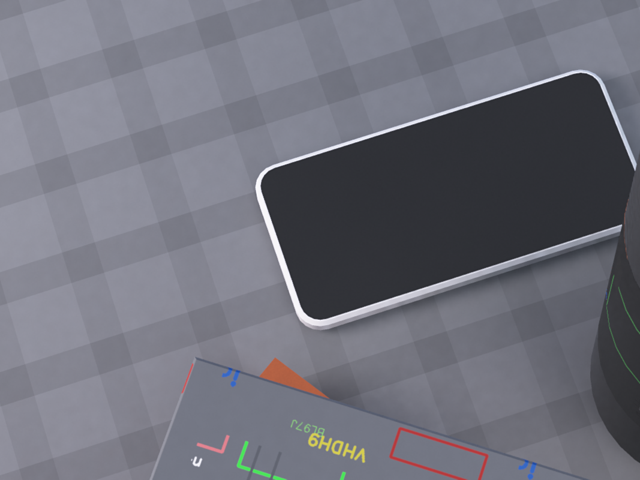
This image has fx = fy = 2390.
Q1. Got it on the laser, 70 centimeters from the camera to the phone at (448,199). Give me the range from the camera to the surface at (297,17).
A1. about 72.9 centimeters

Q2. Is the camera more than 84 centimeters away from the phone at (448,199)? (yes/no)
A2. no

